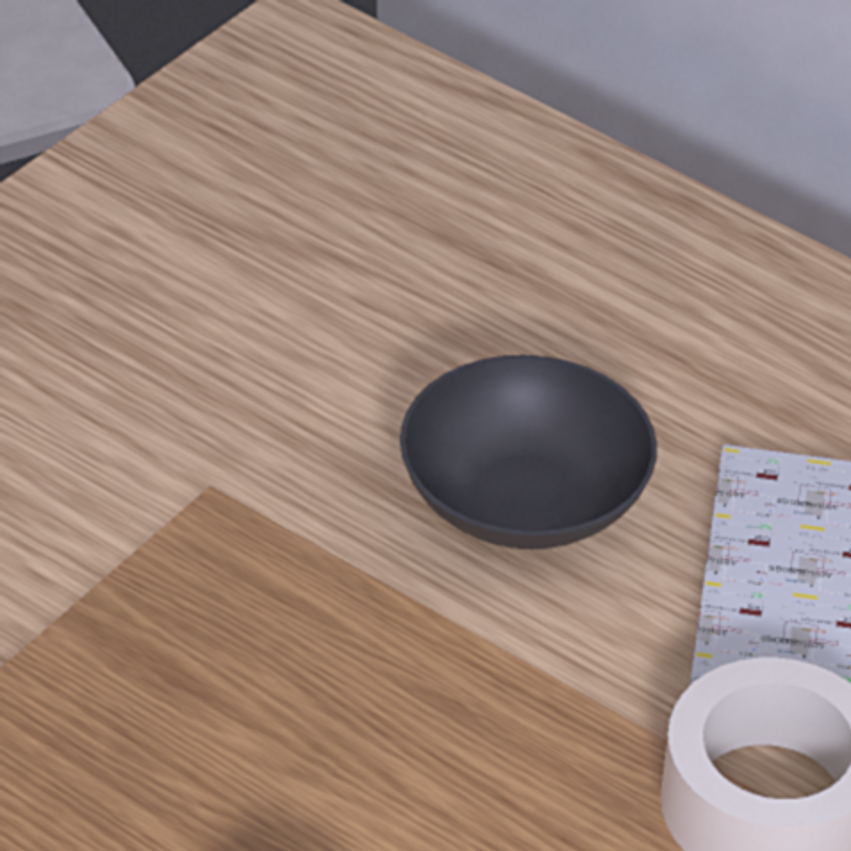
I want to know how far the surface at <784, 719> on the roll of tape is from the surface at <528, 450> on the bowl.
approx 0.25 m
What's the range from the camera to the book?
1.77 m.
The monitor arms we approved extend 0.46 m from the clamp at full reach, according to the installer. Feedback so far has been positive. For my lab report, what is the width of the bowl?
I'd say 0.14 m.
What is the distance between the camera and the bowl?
The bowl sits about 1.82 m away.
